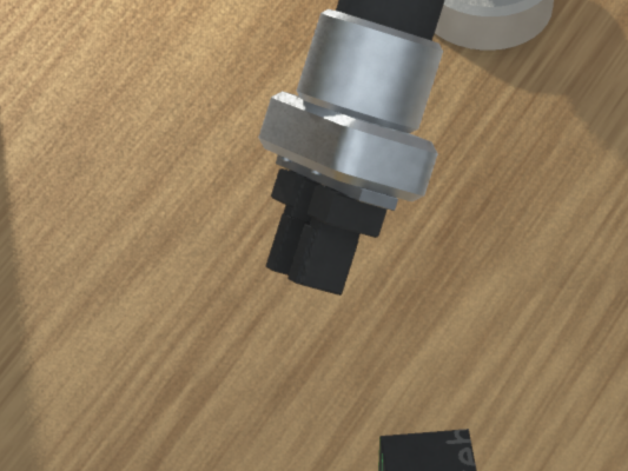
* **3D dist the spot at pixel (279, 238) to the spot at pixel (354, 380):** 0.2 meters
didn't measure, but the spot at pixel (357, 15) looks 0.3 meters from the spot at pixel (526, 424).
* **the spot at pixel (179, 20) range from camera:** 1.62 meters
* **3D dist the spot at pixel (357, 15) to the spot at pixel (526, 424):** 0.29 meters
